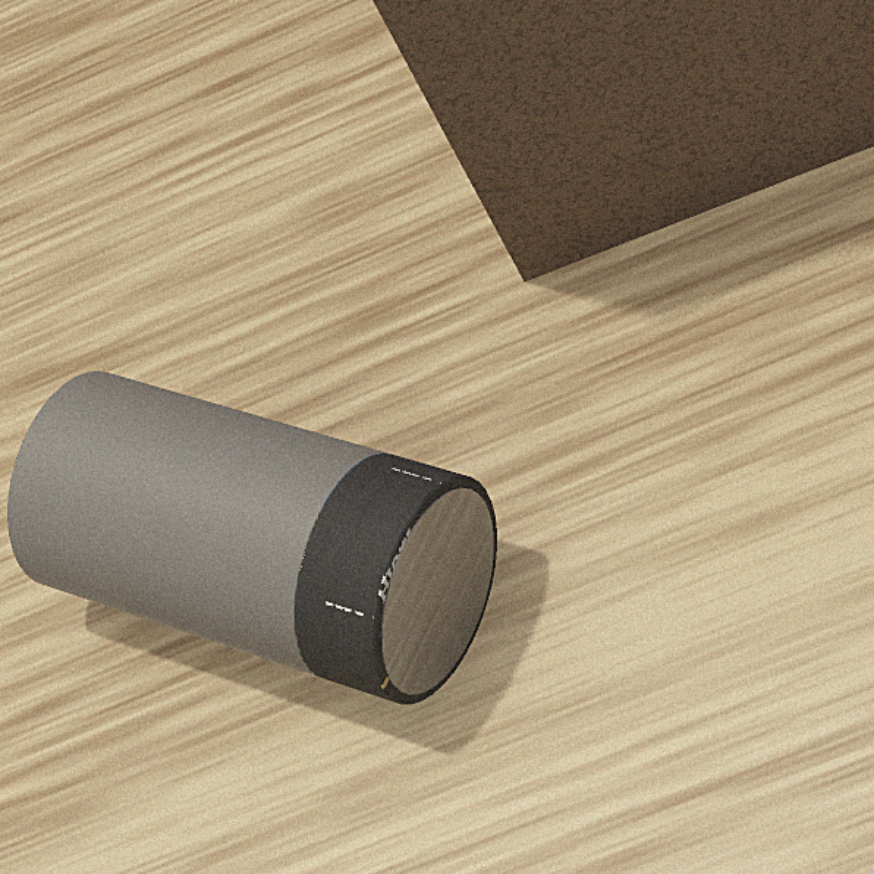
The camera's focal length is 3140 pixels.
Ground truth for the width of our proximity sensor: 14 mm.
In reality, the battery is 25 mm wide.
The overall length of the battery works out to 55 mm.
